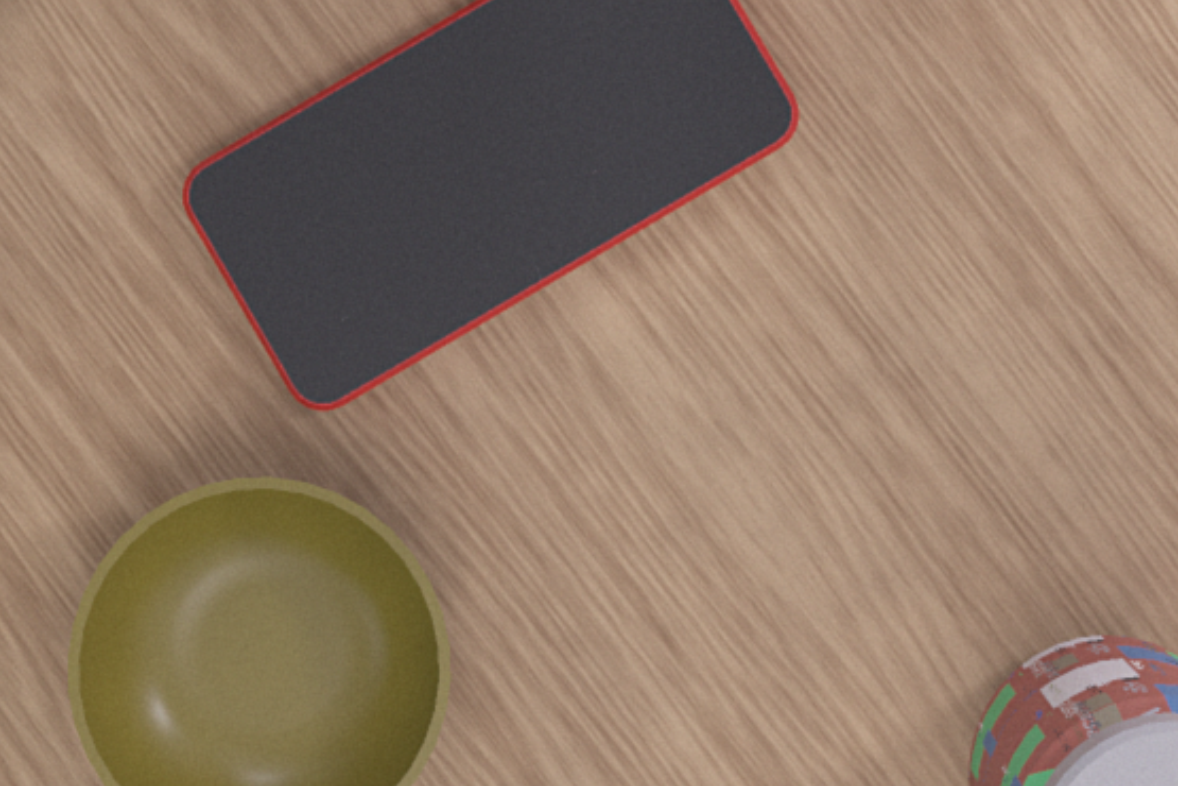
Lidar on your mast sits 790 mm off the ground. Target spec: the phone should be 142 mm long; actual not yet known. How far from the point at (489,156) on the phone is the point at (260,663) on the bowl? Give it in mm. 150 mm.
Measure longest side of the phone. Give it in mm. 157 mm.
